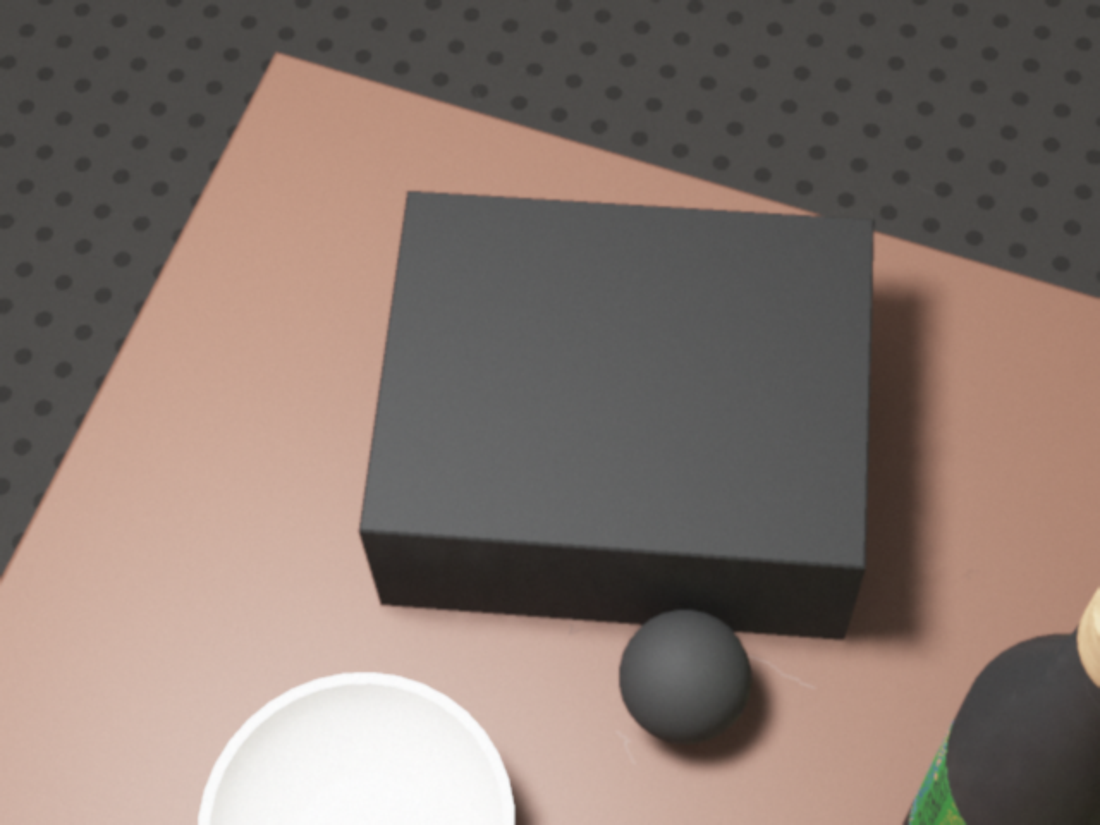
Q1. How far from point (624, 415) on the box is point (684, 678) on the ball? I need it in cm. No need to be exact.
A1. Measured in 3D, the distance from point (684, 678) on the ball to point (624, 415) on the box is 8 cm.

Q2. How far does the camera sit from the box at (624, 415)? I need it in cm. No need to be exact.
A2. Measured from the camera, the box at (624, 415) is 64 cm away.

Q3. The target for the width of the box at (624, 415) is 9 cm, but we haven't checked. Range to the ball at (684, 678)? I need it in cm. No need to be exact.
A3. The distance from the camera to the ball at (684, 678) is 63 cm.

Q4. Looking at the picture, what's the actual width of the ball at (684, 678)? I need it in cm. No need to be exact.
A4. The width across the ball at (684, 678) works out to 4 cm.

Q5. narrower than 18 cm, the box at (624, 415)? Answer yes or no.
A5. Yes.

